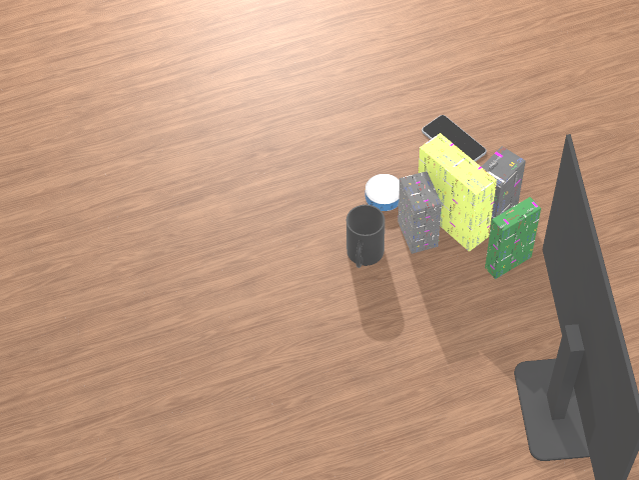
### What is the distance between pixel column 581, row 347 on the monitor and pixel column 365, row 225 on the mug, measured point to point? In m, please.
0.64 m.

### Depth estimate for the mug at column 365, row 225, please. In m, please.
2.69 m.

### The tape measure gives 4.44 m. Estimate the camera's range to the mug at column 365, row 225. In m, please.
4.44 m.

